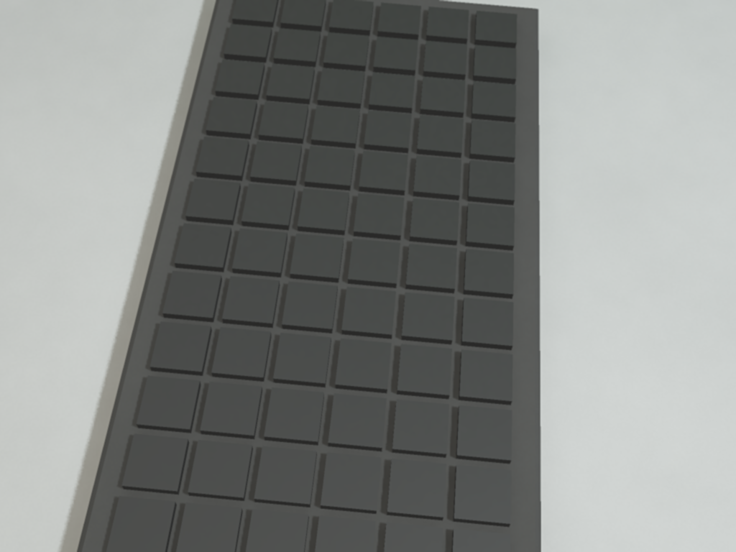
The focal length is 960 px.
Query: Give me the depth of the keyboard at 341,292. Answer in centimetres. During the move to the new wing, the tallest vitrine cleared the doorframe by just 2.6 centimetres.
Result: Roughly 31.4 centimeters.
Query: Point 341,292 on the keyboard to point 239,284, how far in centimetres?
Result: Roughly 3.3 centimeters.
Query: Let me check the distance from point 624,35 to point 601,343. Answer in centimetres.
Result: Roughly 14.8 centimeters.
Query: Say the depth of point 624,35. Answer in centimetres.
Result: Roughly 40.1 centimeters.
